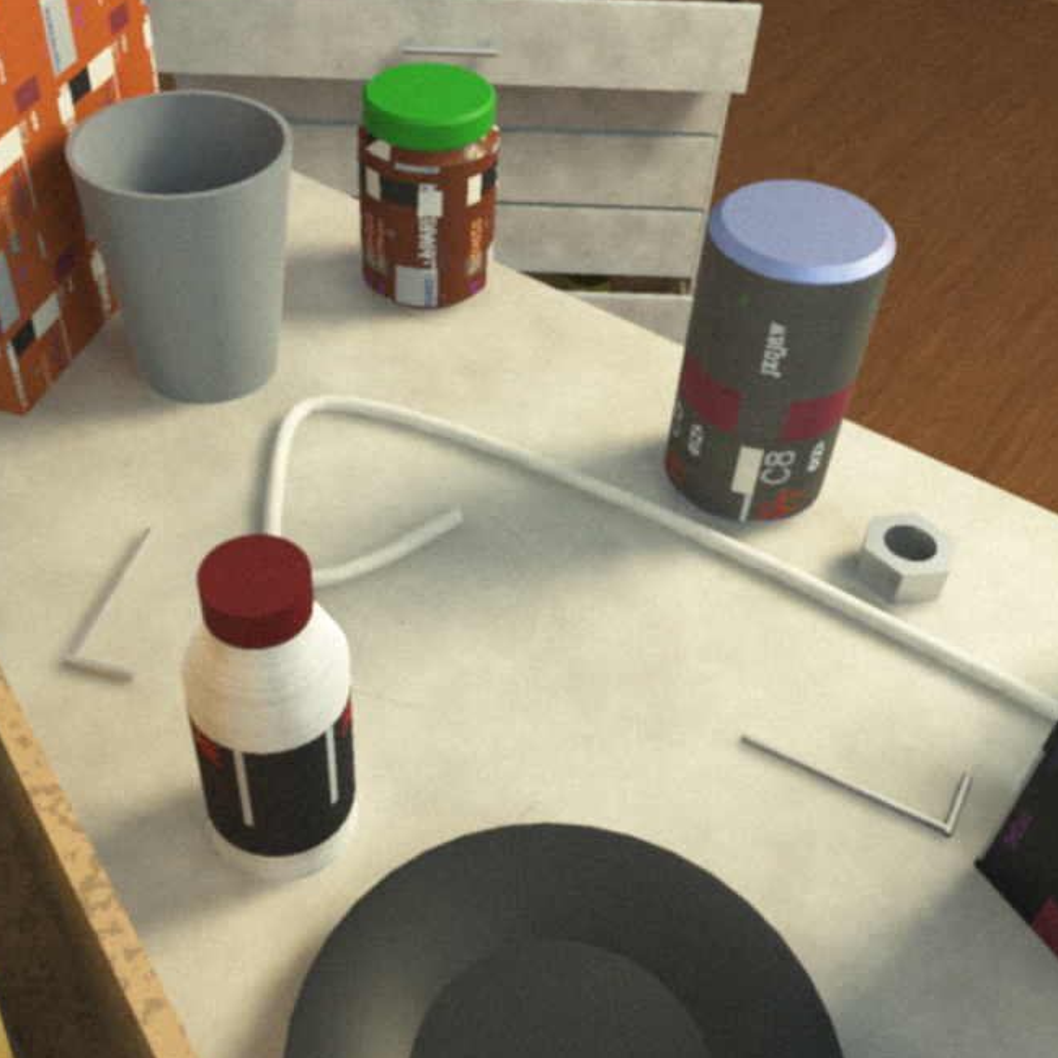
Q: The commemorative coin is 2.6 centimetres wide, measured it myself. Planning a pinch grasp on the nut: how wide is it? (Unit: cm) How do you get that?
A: Depth ≈ 48.1 cm
Edge pixels: (863, 544), (948, 574)
Span in the image = √((948 - 863)² + (574 - 544)²) = 90 px
Focal length ≈ 1280 px
Physical span = depth × span in the image / focal length = 48.1 × 90 / 1280 = 3.4 cm
